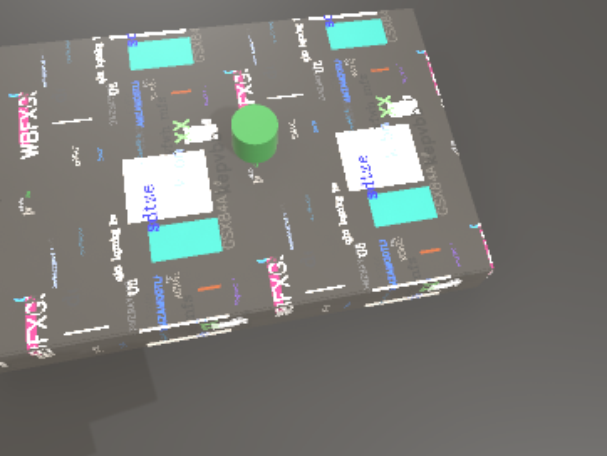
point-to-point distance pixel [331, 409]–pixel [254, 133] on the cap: 13 centimetres
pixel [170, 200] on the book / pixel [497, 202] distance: 17 centimetres
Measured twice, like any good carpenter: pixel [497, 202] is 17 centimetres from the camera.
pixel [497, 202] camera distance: 17 centimetres
